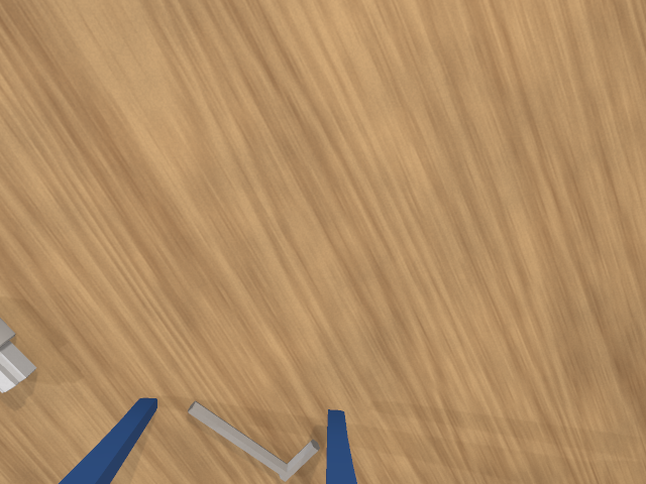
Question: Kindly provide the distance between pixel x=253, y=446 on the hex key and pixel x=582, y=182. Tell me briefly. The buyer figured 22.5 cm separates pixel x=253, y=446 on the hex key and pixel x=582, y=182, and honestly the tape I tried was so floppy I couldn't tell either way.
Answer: I get 17.4 cm.

